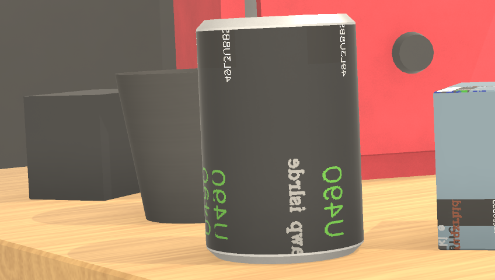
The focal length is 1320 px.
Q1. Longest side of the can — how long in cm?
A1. 10.9 cm

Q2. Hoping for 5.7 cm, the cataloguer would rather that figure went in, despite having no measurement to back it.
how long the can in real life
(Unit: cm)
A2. 10.9 cm

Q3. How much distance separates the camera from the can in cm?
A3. 57.9 cm

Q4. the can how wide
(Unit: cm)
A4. 7.2 cm

